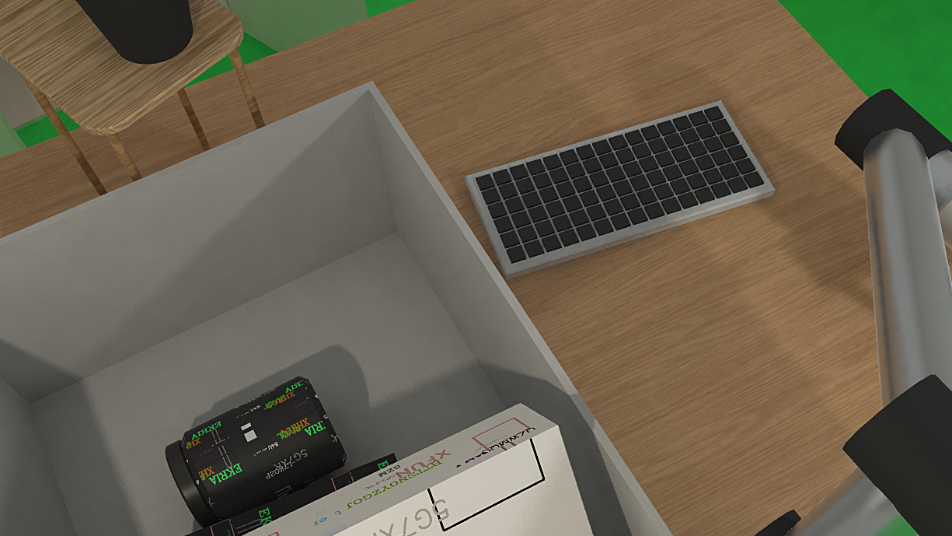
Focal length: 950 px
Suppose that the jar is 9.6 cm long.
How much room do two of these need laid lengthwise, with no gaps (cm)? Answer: That would be 19.2 cm.
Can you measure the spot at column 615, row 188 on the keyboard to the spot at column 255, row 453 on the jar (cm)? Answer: Straight line: 33.3 cm.
